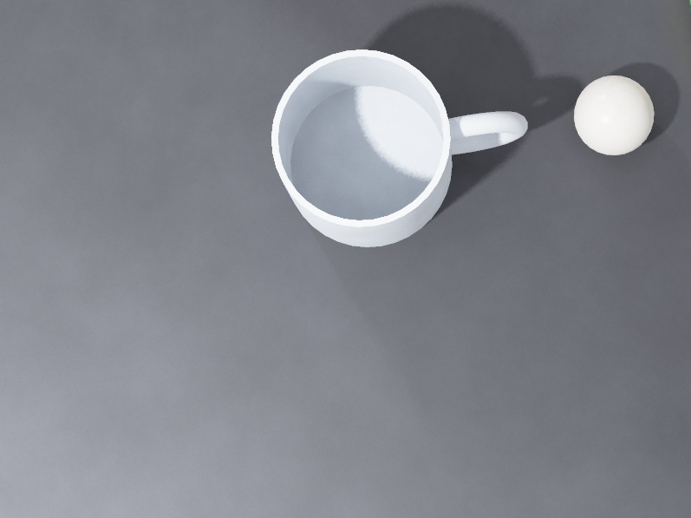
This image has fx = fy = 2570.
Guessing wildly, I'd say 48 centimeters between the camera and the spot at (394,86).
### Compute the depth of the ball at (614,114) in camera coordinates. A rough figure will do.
Seen from the camera, the ball at (614,114) lies at a depth of 121 centimeters.

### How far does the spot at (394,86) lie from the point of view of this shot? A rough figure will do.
The spot at (394,86) is at a depth of 124 centimeters.

